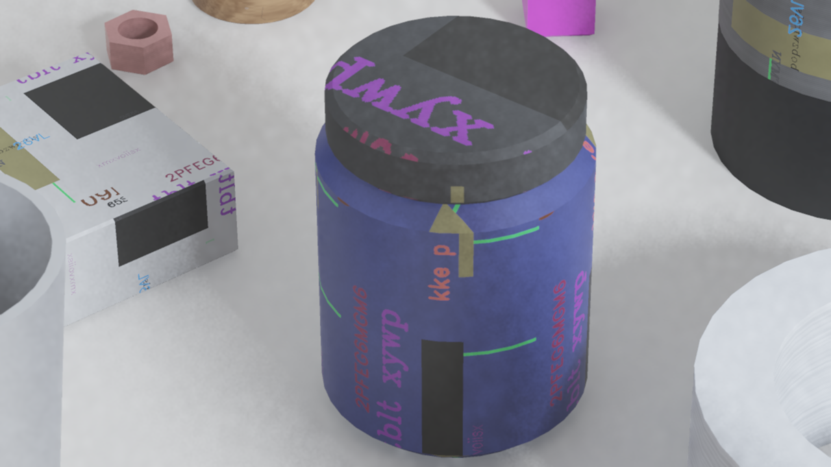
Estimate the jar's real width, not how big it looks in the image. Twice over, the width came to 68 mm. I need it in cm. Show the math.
Real span ≈ 6.8 cm, as given
There's nothing to calculate: the width is 6.8 cm.
